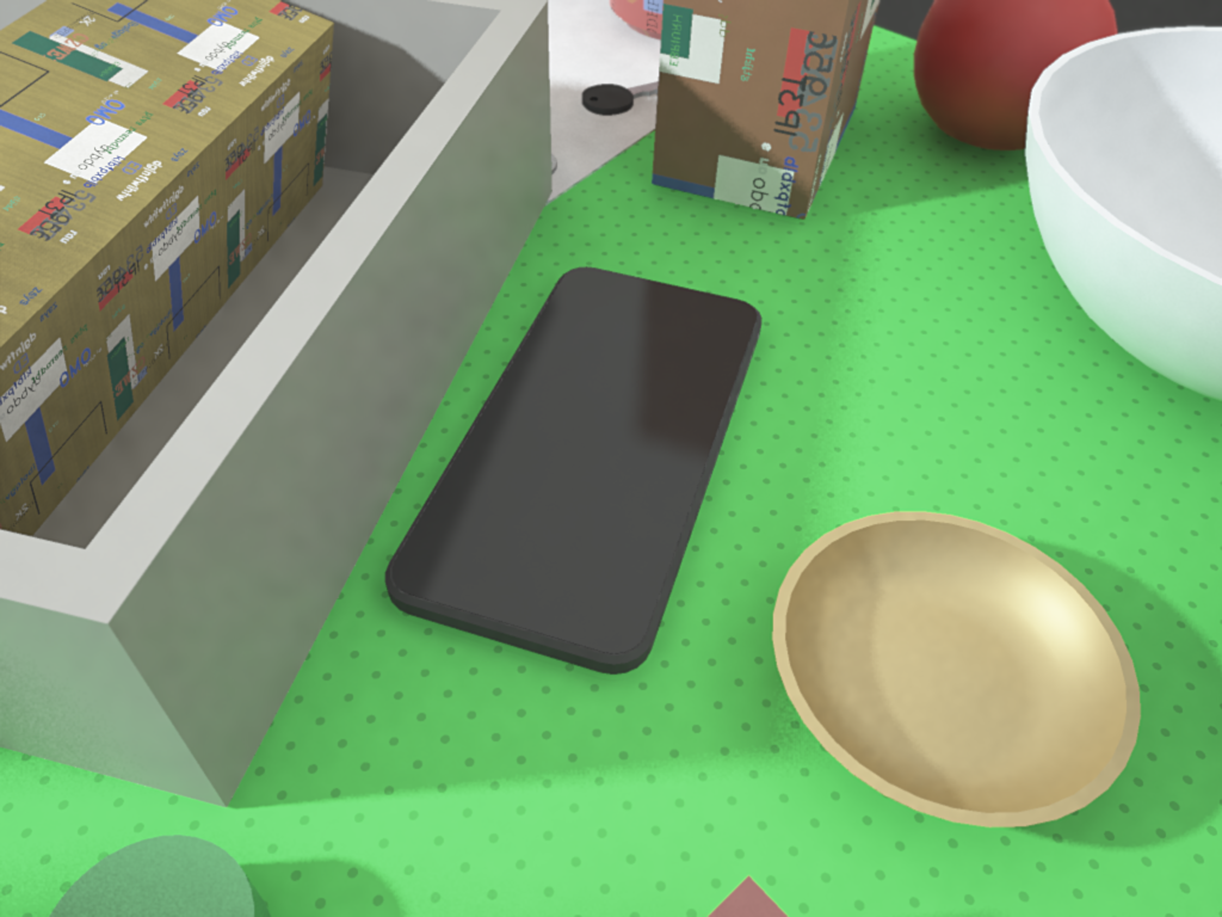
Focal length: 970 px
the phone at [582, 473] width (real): 73 millimeters
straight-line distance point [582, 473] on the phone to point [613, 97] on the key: 229 millimeters
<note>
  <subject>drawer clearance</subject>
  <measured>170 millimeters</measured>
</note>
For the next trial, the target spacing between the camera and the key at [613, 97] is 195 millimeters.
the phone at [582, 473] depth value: 279 millimeters
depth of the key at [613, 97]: 436 millimeters
